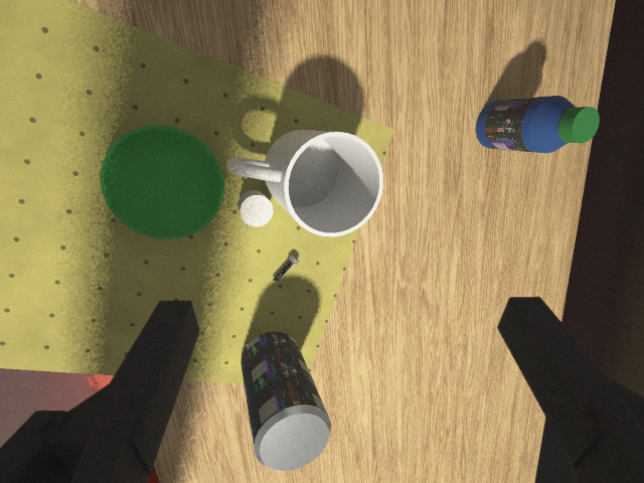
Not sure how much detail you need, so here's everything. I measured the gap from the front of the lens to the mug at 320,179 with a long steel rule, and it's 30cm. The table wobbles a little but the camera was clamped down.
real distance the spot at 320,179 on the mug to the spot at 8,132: 21cm
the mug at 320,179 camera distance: 30cm
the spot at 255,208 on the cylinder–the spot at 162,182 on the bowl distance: 7cm
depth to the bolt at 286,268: 31cm
